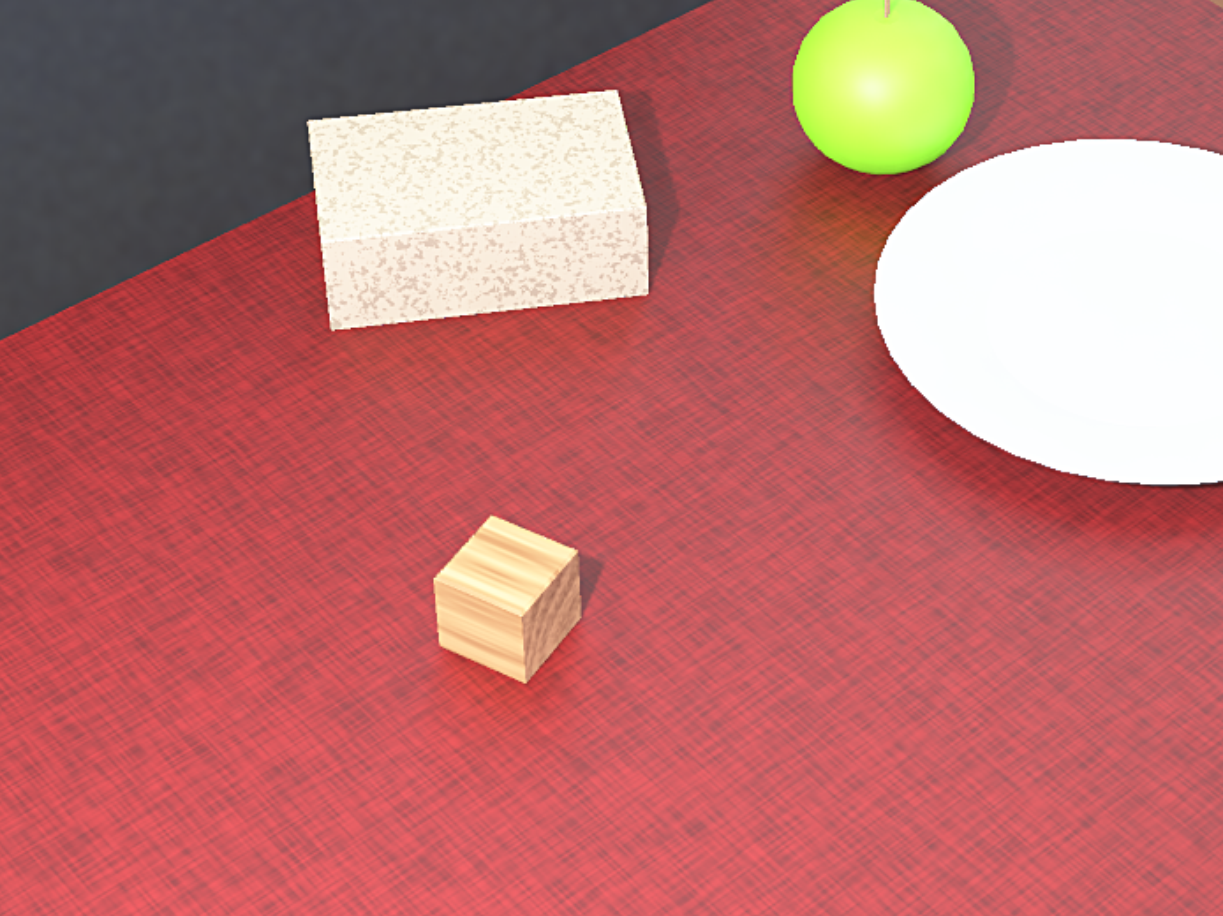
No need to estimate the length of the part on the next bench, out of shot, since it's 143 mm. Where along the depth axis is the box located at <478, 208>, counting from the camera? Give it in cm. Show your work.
Physical size ≈ 12.8 cm
Edge pixels: (319, 225), (639, 190)
Apparent size = √((639 − 319)² + (225 − 190)²) = 322 px
Focal length ≈ 2900 px
Depth = focal length × physical size / apparent size = 2900 × 12.8 / 322 = 115.3 cm
